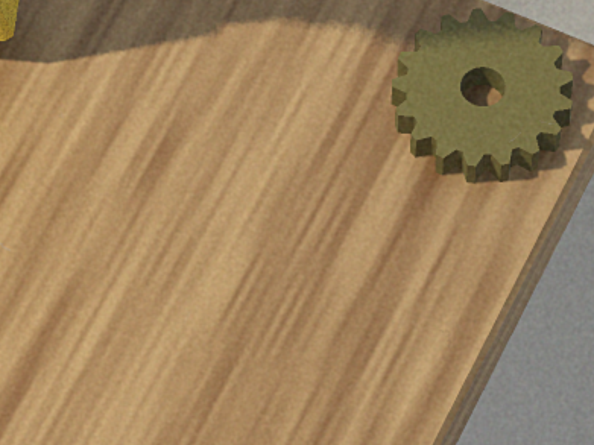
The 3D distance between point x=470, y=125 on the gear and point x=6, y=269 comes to 0.16 m.
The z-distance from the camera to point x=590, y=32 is 2.24 m.
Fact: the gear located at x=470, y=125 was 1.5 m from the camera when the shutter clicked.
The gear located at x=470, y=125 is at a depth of 1.5 m.
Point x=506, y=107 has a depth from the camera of 1.5 m.
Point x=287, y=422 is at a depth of 1.46 m.
